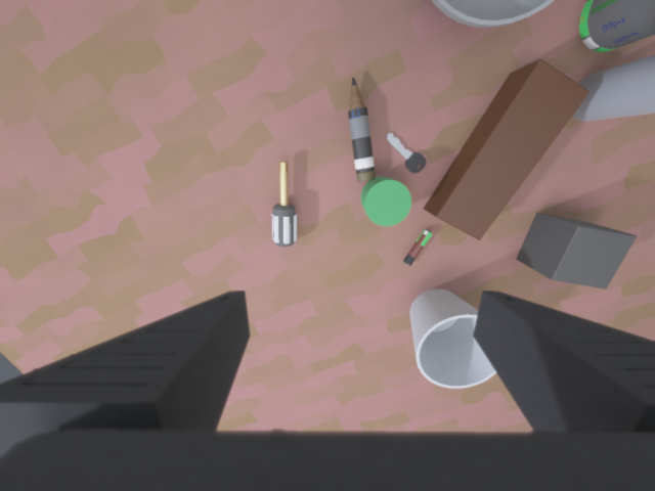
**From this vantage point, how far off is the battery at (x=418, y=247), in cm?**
About 29.9 centimeters.

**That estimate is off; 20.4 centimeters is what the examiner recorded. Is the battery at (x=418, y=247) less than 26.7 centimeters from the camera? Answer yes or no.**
yes

